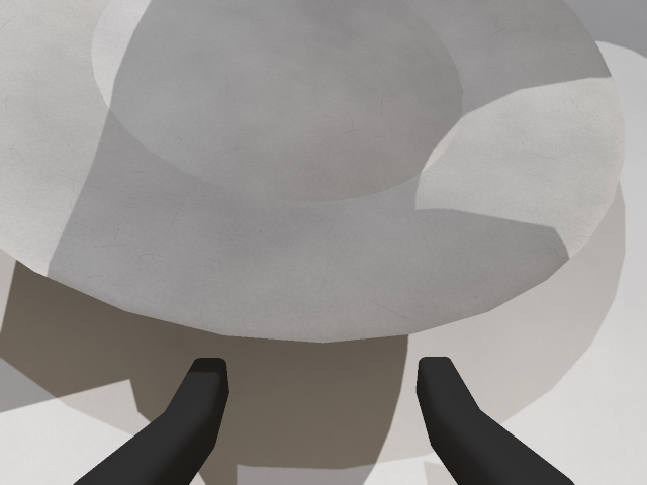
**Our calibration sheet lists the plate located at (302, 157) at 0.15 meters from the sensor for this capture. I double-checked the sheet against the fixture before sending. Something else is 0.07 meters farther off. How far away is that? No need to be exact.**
0.22 meters

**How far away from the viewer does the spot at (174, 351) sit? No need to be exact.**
Roughly 0.12 meters

